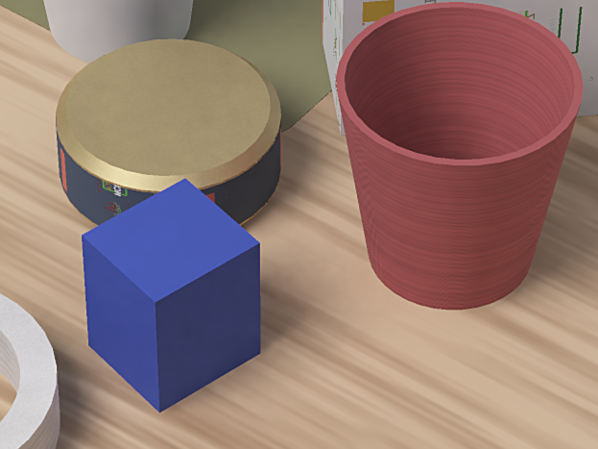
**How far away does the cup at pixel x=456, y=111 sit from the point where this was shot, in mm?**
Maybe 1116 mm.

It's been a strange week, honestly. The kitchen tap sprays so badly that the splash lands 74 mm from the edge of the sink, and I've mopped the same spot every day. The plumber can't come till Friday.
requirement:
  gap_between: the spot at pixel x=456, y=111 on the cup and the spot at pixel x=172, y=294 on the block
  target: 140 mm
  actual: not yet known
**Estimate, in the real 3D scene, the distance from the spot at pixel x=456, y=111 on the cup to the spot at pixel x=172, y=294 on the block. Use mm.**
They're about 151 mm apart.

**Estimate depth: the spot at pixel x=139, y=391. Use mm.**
1067 mm, roughly.

